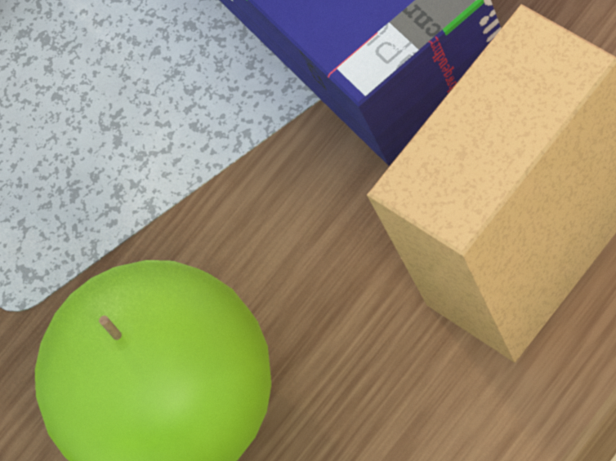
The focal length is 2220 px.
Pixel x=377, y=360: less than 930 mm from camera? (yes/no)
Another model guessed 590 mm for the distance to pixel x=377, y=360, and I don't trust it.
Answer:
yes
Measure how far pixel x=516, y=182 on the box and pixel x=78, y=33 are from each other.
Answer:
approximately 194 mm
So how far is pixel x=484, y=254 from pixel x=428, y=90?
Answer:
approximately 86 mm
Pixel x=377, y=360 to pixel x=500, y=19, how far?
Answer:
approximately 111 mm
